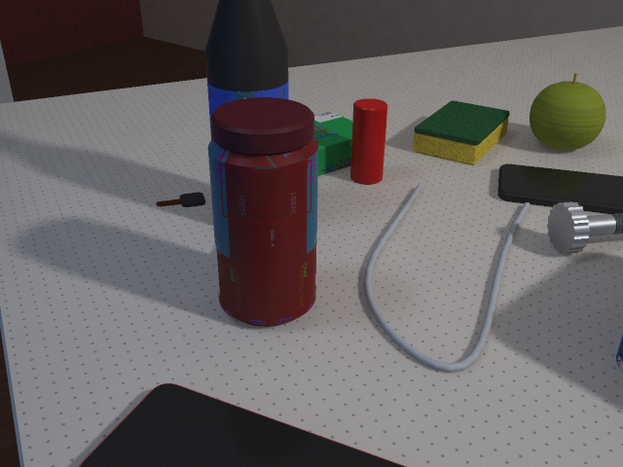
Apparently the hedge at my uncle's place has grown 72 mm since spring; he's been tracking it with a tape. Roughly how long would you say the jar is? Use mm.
Roughly 139 mm.
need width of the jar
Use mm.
Approximately 61 mm.
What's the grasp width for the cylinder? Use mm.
It measures about 29 mm.
